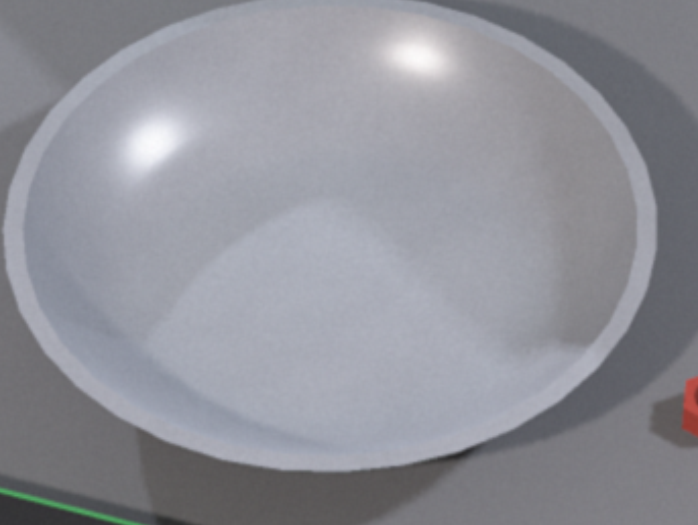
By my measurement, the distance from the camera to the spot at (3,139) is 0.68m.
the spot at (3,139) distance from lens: 0.68m.
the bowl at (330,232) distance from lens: 0.656m.
